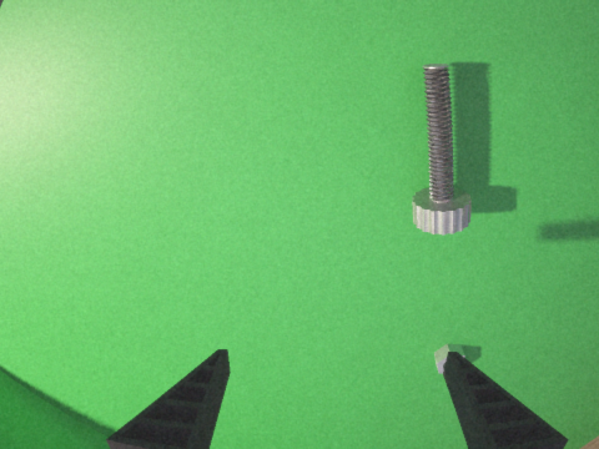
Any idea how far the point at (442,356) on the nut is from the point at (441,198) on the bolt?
In the real scene, the point at (442,356) on the nut and the point at (441,198) on the bolt are separated by 16 cm, point to point.
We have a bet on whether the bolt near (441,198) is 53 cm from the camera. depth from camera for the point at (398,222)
The point at (398,222) sits 27 cm from the camera.
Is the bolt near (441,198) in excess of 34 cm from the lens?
no
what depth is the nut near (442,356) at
The distance between the lens and the nut near (442,356) is 32 cm.
